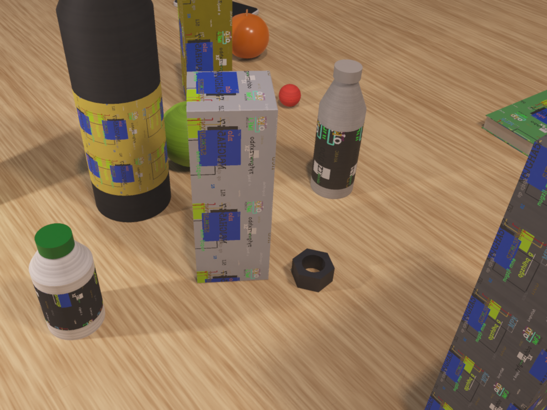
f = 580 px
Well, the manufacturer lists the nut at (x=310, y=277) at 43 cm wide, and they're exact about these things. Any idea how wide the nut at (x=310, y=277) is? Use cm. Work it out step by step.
43 cm can't be right, so I'll go by the picture.
Depth ~ 59.4 cm
Endpoints: (292, 265), (333, 274)
Size in pixels = sqrt((333 - 292)**2 + (274 - 265)**2) = 42 px
Real size = depth * size in pixels / focal length = 59.4 * 42 / 580 = 4.3 cm
